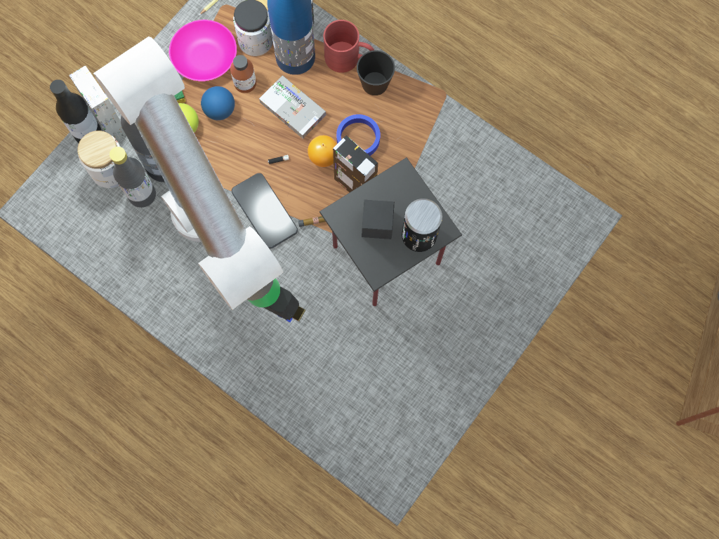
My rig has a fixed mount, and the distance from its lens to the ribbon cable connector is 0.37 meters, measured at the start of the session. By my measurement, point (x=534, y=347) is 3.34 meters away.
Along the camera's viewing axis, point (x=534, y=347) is 3.34 meters out.
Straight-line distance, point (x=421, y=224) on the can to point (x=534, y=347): 1.29 meters.
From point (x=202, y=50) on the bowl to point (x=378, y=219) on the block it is 0.84 meters.
